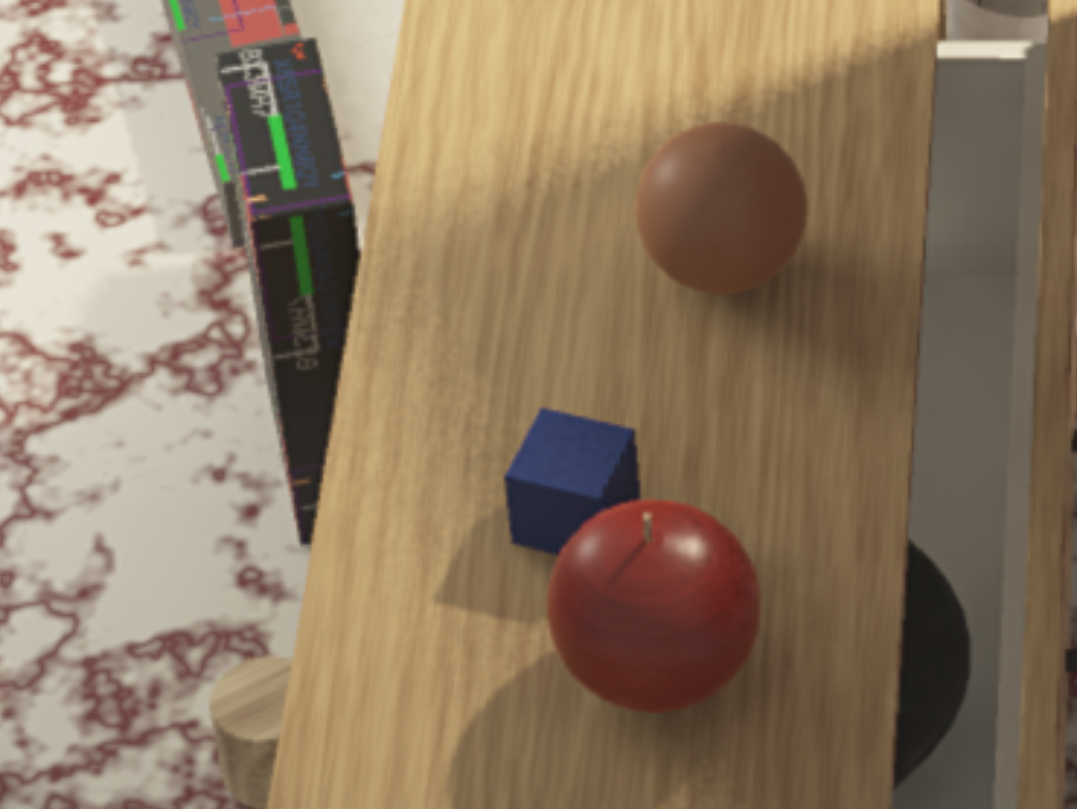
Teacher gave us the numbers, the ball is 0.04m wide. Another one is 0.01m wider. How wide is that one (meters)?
0.05m
